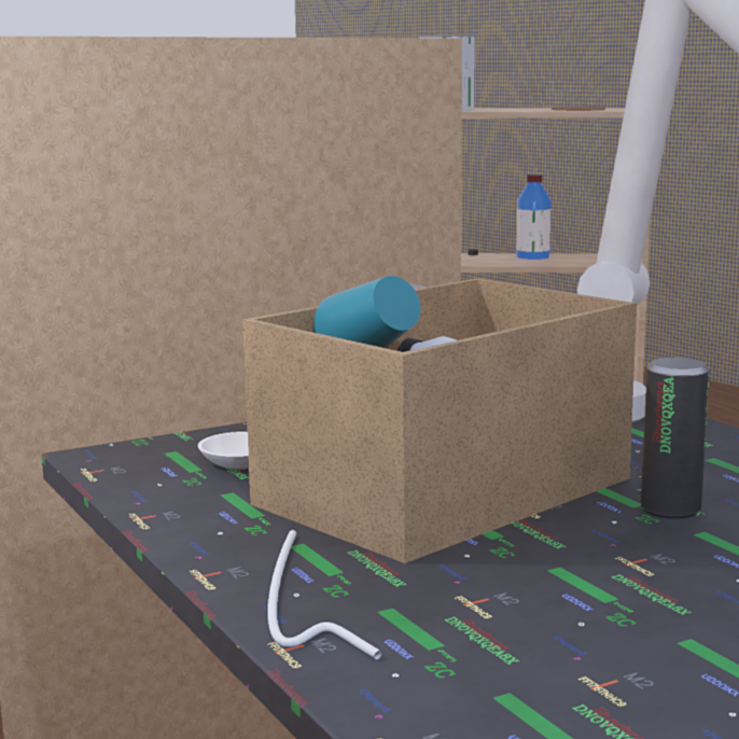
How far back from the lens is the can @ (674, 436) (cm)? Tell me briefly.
Somewhere near 108.1 centimetres.
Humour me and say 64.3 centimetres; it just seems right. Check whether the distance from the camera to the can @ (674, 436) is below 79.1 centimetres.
no
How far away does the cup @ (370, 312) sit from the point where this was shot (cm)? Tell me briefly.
I'd say 110.5 centimetres.
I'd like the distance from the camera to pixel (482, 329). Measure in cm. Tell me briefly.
Roughly 131.4 centimetres.
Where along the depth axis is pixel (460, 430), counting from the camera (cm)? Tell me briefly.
Maybe 103.5 centimetres.
